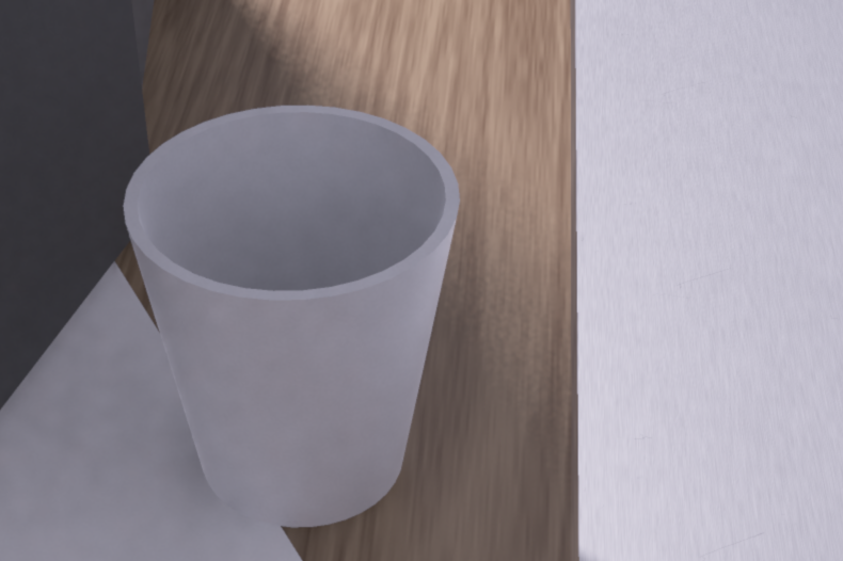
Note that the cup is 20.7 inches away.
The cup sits 20.7 inches from the camera.
